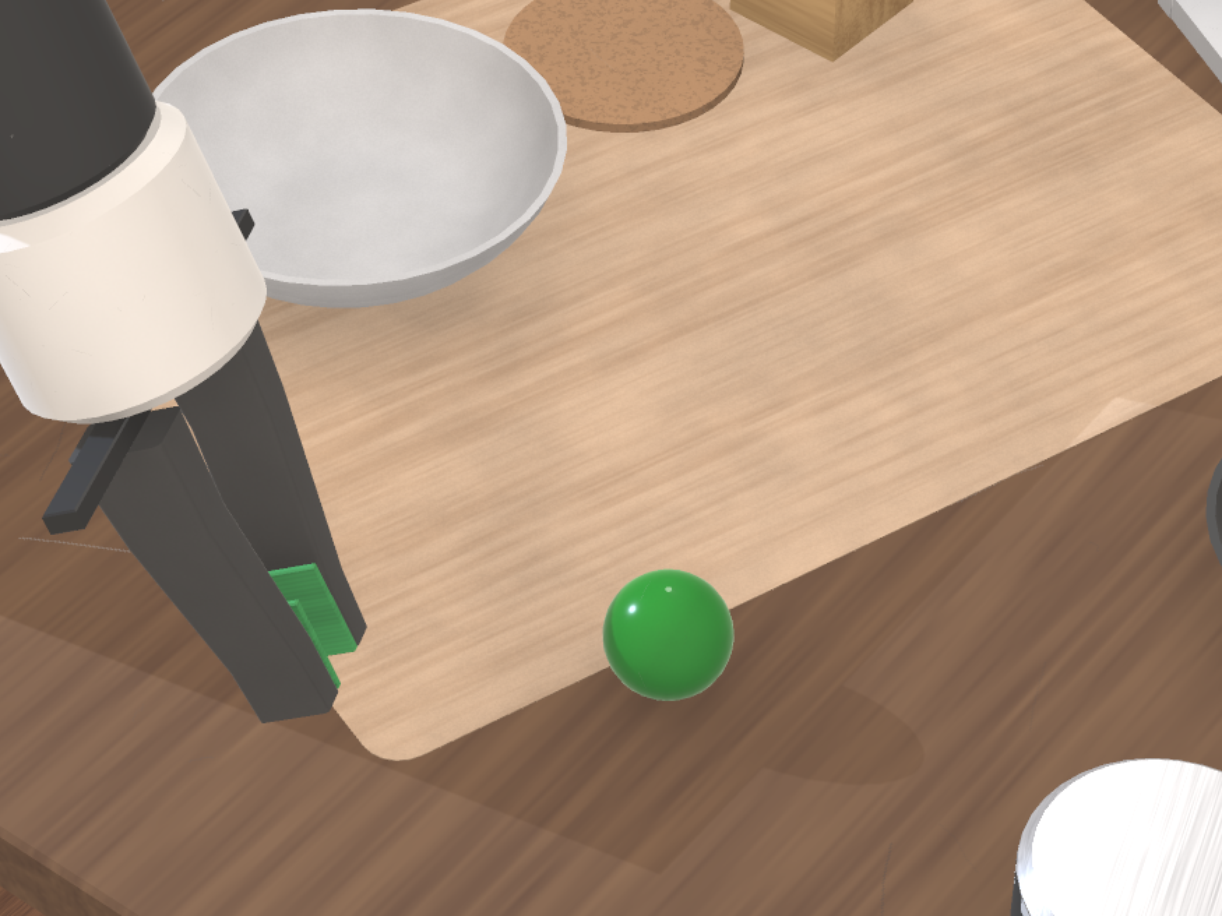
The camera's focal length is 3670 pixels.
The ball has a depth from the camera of 109.1 cm.
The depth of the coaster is 134.9 cm.
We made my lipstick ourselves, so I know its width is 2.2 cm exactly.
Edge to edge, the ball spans 3.9 cm.
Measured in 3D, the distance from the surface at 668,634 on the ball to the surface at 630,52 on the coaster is 32.2 cm.
